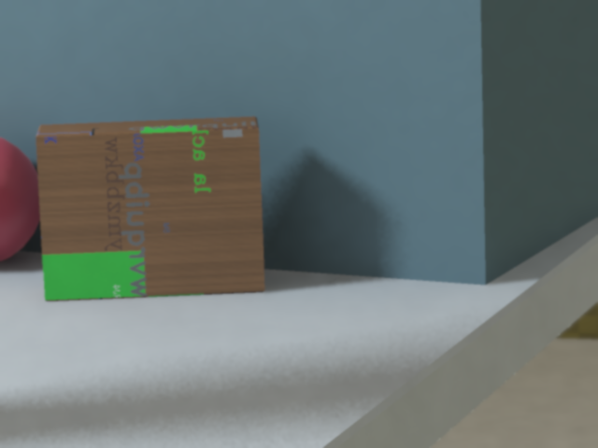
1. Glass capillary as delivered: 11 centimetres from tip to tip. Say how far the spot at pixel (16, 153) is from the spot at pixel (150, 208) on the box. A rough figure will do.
9 centimetres
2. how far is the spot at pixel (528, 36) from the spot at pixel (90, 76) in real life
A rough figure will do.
19 centimetres
